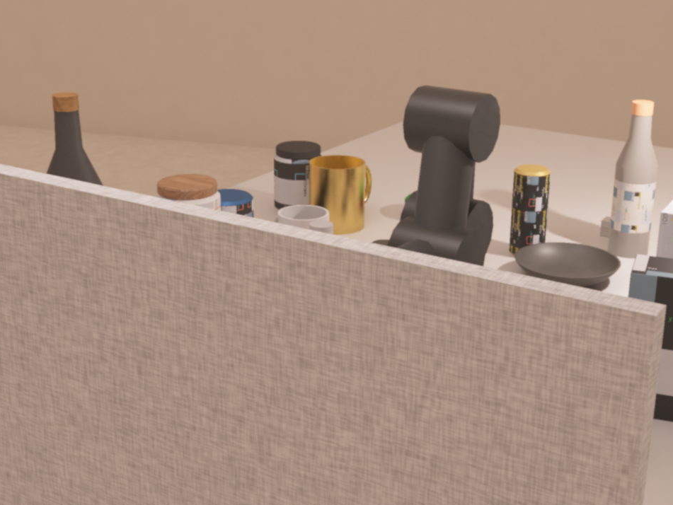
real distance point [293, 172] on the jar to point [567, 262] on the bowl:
48 centimeters
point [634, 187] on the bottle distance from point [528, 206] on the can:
16 centimeters
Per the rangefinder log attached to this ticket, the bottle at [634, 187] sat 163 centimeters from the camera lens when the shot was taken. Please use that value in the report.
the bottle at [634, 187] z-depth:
163 centimeters
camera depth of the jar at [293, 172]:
183 centimeters
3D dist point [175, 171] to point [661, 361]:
366 centimeters
